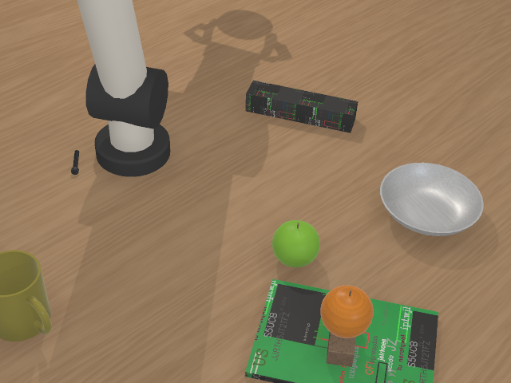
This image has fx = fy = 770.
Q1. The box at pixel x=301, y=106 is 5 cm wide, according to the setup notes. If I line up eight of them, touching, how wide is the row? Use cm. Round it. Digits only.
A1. 40

